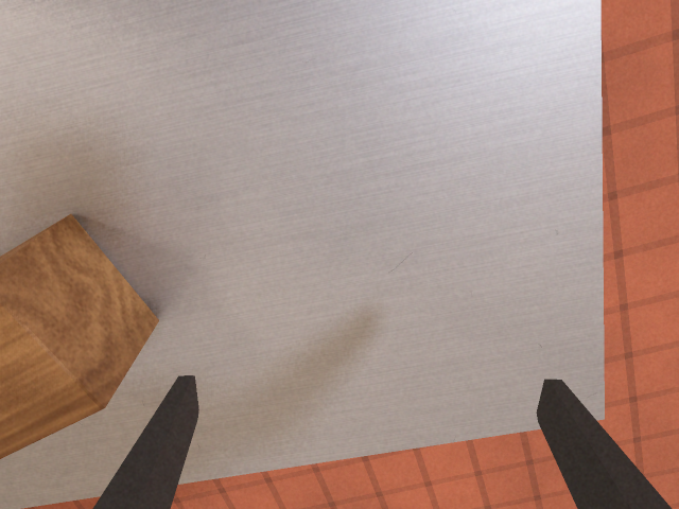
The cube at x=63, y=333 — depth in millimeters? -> 167 millimetres
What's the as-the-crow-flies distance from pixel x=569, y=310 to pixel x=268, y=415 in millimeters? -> 140 millimetres
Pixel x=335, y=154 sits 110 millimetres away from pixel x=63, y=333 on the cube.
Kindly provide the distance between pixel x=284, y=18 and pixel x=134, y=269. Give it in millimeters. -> 113 millimetres
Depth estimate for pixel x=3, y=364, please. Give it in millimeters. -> 161 millimetres
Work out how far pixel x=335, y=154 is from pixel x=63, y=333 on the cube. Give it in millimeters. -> 110 millimetres
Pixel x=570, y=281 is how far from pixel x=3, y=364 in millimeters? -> 205 millimetres
